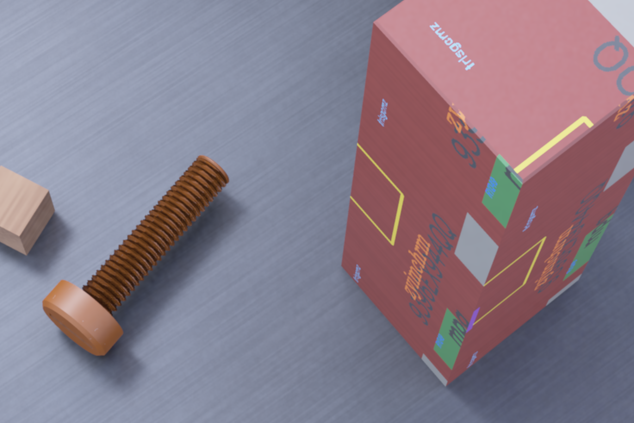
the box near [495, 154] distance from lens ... 17.7 in.
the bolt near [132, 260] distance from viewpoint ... 24.5 in.
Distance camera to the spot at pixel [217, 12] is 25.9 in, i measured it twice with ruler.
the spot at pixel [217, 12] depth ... 25.9 in.
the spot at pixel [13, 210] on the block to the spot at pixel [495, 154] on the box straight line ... 9.2 in.
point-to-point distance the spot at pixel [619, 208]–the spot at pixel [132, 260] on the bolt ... 7.2 in.
